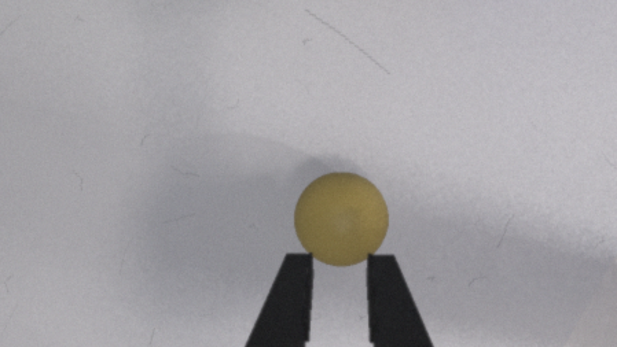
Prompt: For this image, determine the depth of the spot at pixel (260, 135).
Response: 19.3 centimetres

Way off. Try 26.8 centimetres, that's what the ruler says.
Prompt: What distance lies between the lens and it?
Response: 26.8 centimetres

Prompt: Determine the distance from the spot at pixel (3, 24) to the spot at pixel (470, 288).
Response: 33.6 centimetres

